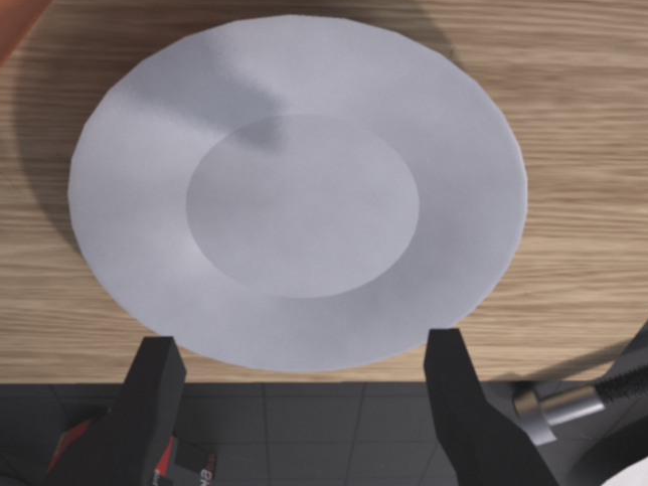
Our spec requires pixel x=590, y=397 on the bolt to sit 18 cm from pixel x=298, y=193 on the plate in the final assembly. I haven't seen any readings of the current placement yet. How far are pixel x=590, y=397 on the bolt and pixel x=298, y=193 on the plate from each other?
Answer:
about 19.9 cm
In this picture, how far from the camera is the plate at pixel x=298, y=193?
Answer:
about 17.9 cm
